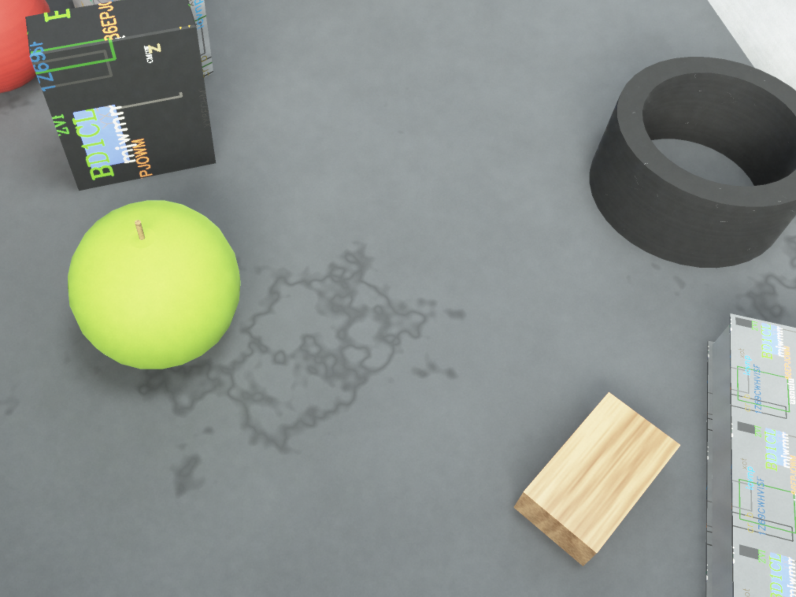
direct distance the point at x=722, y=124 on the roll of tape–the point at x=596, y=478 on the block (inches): 9
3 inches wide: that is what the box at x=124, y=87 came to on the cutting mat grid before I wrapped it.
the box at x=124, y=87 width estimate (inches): 3
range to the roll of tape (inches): 17
